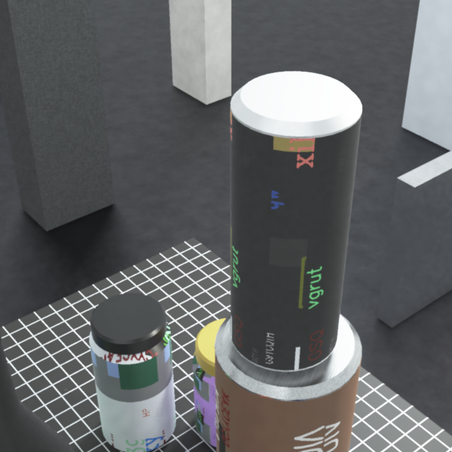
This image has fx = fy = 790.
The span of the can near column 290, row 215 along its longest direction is 13.8 cm.
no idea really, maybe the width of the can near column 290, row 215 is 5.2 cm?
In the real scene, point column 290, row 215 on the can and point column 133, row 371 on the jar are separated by 30.6 cm, point to point.
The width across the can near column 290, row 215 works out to 5.1 cm.
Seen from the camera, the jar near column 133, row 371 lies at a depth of 59.1 cm.
